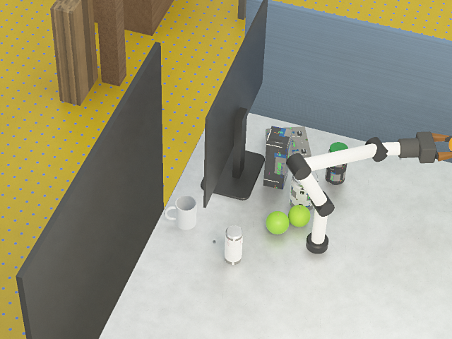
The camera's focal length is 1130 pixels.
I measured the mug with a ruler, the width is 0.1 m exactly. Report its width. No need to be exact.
0.1 m
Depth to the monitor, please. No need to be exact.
3.5 m
